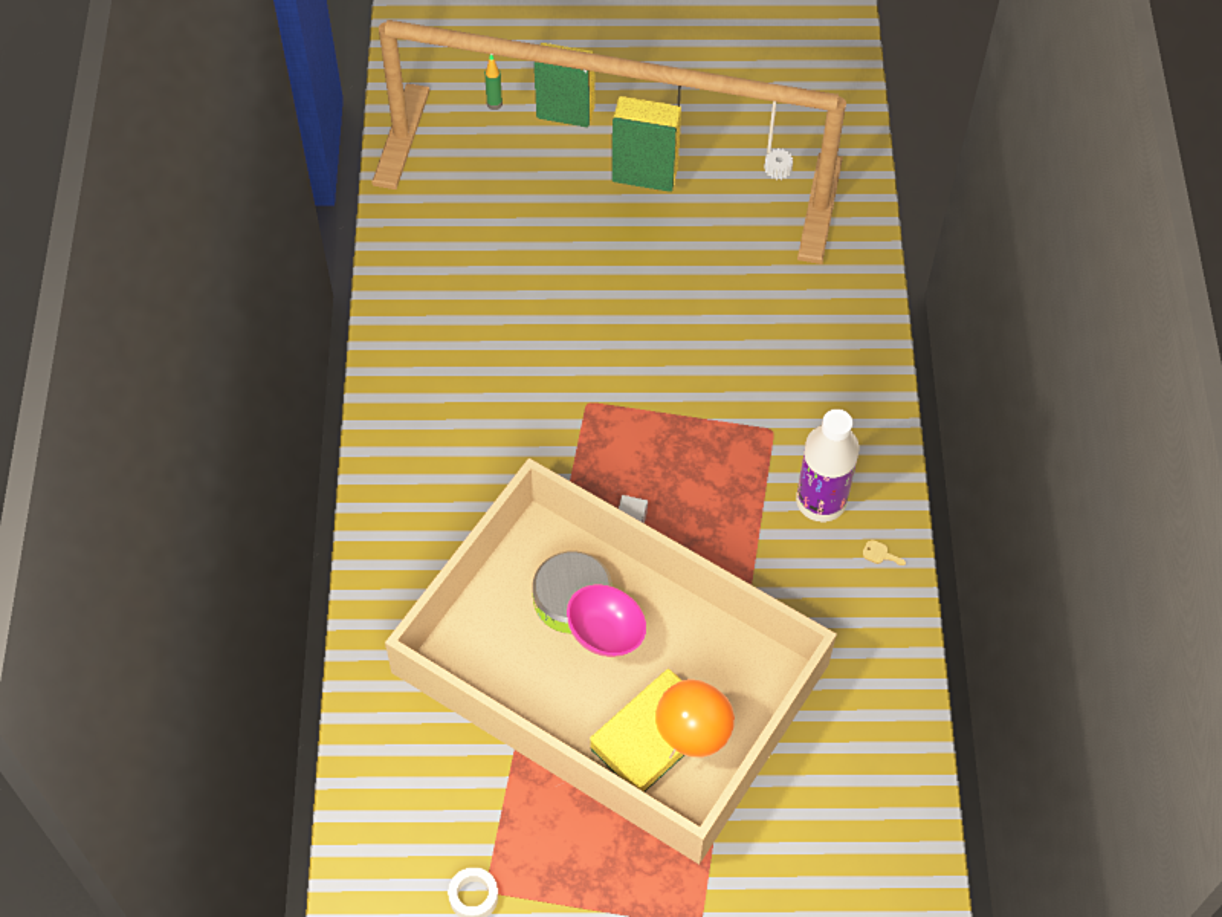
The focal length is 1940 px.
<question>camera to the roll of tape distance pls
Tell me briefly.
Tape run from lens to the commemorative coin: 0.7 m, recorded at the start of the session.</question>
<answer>Close to 1.91 m.</answer>
